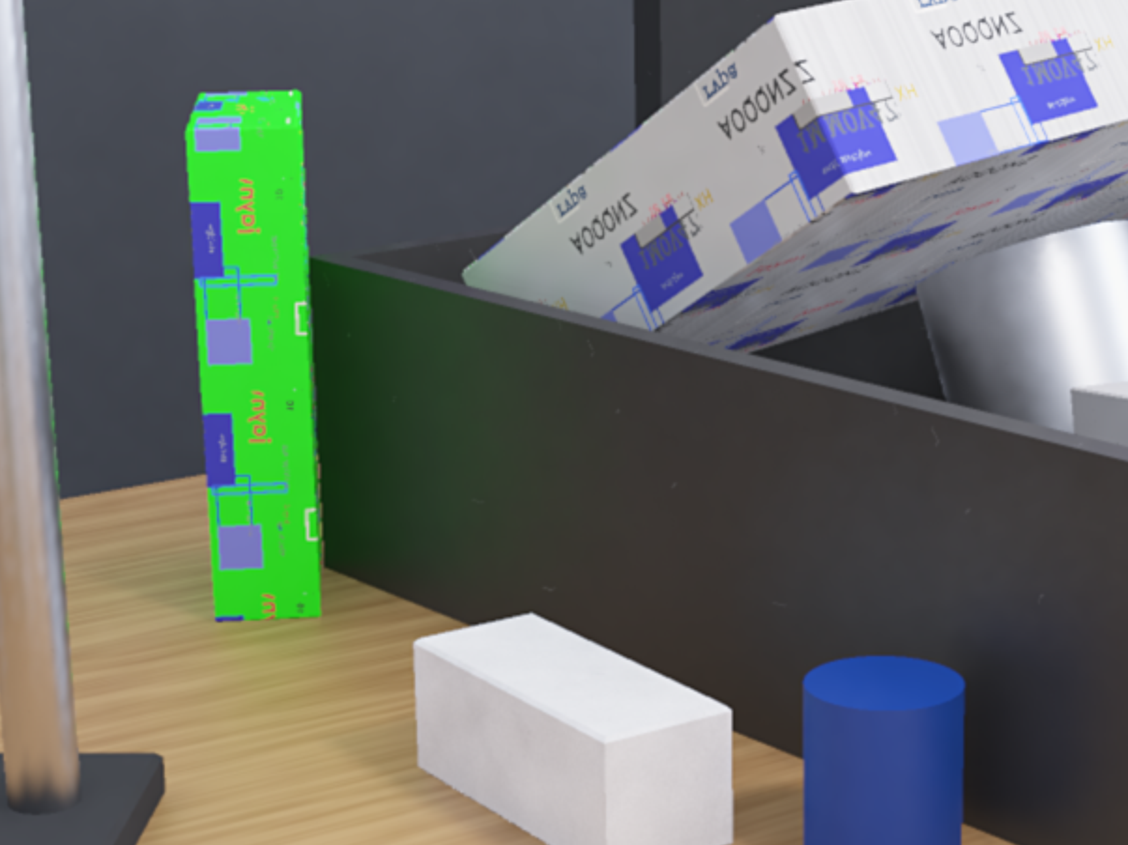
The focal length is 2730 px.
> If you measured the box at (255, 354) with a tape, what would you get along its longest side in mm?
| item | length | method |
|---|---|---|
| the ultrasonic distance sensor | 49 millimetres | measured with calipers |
189
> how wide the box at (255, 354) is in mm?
38
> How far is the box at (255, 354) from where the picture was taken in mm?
950
